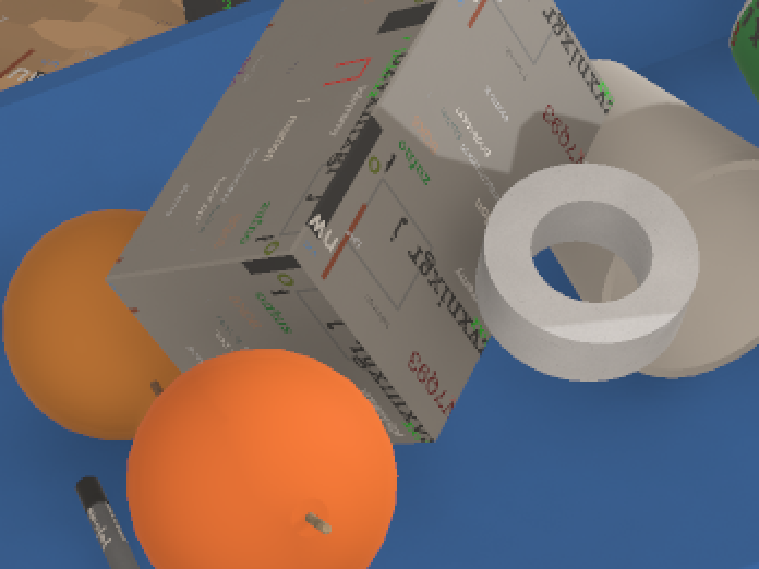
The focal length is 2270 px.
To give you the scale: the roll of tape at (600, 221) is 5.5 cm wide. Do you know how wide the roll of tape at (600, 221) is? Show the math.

Actual size ≈ 5.5 cm (your figure)
Answer: 5.5 cm
